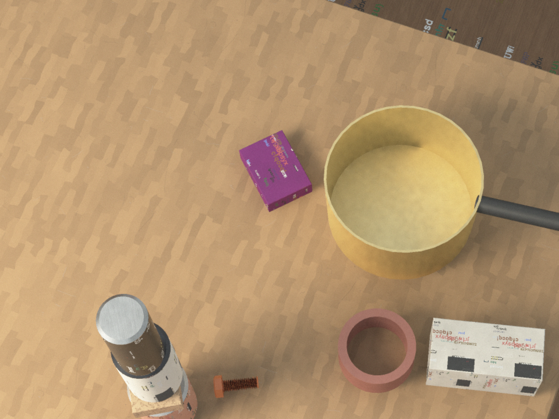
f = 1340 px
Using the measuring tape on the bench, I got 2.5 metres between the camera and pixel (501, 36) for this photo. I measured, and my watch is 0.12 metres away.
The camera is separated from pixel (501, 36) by 2.5 metres.
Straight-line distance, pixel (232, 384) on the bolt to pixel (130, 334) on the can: 0.34 metres.
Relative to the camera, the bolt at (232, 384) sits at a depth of 1.48 metres.
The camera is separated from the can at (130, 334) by 1.16 metres.
